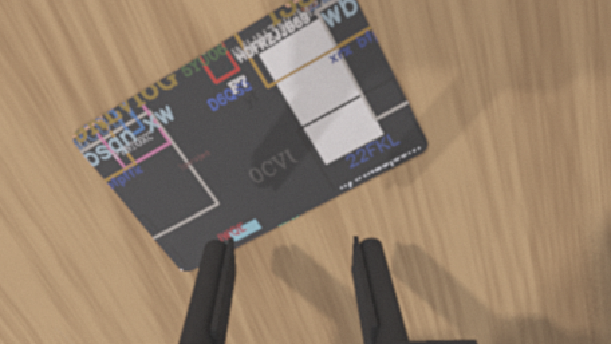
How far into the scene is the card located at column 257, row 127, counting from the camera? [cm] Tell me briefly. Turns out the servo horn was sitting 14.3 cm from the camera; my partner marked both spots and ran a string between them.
13.2 centimetres or so.
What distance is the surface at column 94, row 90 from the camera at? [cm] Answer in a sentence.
Its depth is about 12.9 centimetres.
